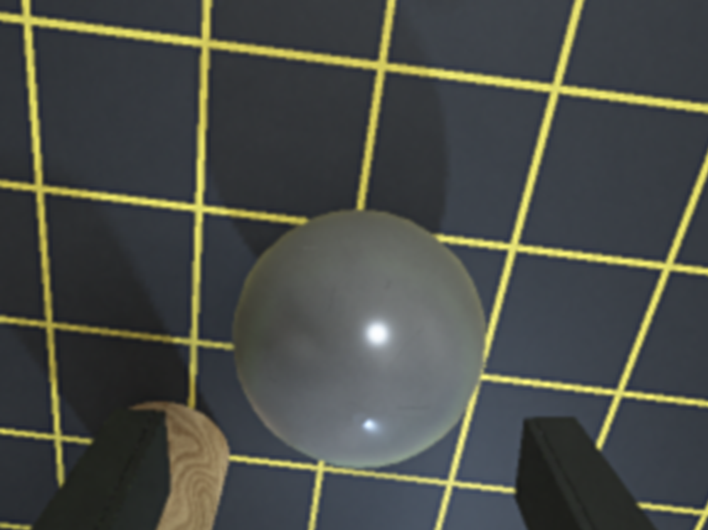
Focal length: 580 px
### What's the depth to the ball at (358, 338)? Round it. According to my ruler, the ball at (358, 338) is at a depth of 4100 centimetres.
I think there's been a mix-up: it looks like 13 centimetres, not 4100 centimetres.

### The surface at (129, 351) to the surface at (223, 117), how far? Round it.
roughly 9 centimetres

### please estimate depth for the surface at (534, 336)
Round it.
roughly 20 centimetres

